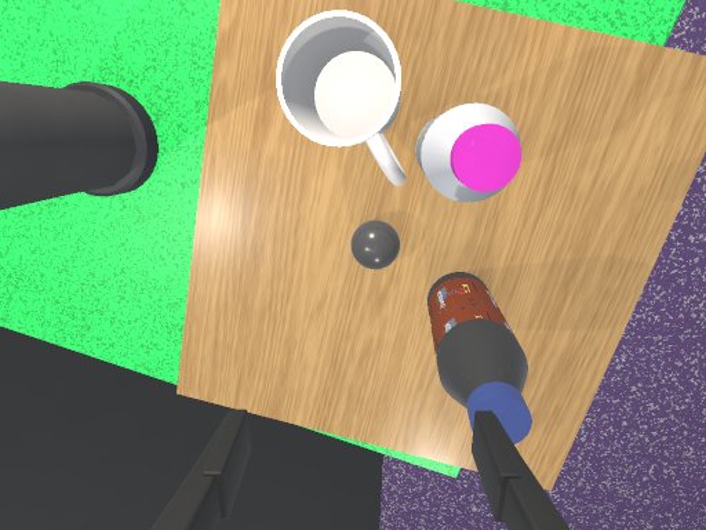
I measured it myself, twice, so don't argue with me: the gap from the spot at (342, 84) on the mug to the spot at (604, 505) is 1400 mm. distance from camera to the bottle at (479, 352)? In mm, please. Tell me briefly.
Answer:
255 mm.
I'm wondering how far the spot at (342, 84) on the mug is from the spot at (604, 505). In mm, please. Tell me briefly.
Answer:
It's 1400 mm.
